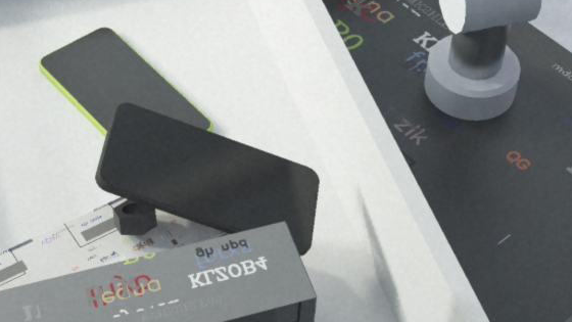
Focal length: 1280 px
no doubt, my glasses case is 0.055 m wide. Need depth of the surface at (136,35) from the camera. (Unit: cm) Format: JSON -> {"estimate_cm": 110.9}
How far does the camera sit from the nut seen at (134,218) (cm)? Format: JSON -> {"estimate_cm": 85.3}
